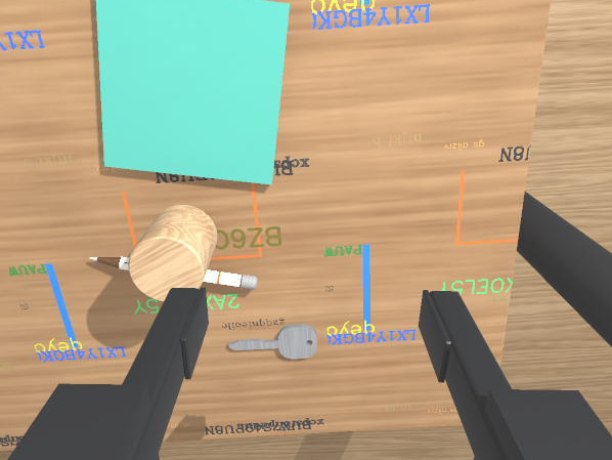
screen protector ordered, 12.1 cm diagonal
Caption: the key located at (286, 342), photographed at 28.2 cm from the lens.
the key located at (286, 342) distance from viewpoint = 28.2 cm
